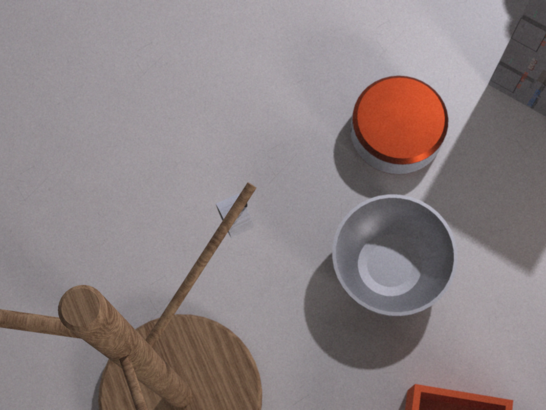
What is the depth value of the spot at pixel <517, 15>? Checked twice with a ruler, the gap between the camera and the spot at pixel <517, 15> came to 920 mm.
920 mm
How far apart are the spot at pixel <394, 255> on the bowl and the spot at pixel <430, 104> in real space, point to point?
146 mm
